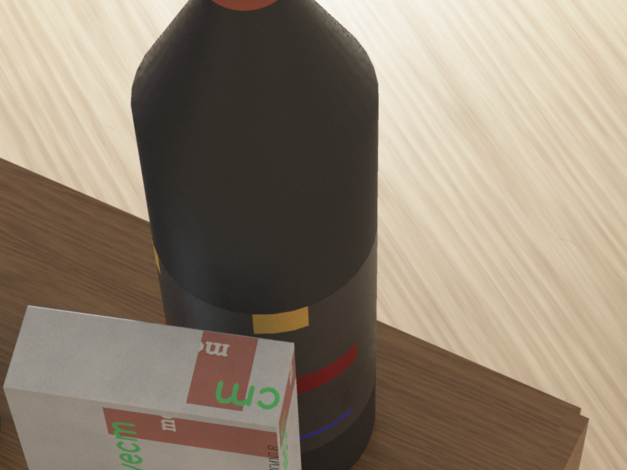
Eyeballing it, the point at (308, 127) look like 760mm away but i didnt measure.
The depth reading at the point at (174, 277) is 731mm.
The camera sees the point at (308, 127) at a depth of 652mm.
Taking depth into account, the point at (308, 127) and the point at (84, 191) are 923mm apart.
